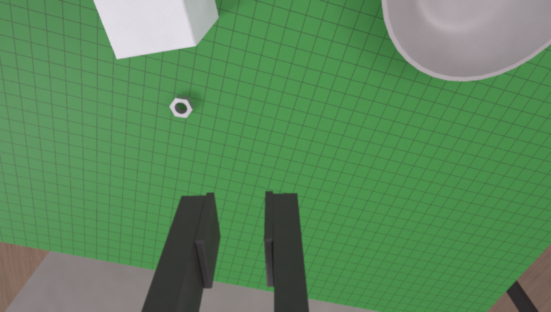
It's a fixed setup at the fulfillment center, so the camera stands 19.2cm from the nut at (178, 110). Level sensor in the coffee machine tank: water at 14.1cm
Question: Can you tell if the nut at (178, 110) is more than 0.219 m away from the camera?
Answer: No

